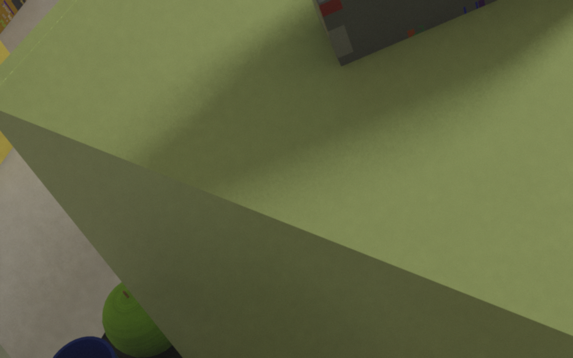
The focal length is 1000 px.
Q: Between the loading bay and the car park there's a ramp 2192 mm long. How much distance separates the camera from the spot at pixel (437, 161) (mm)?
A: 471 mm from the camera.
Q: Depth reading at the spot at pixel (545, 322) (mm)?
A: It's 405 mm away.
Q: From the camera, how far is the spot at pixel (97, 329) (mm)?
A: Approximately 2183 mm.
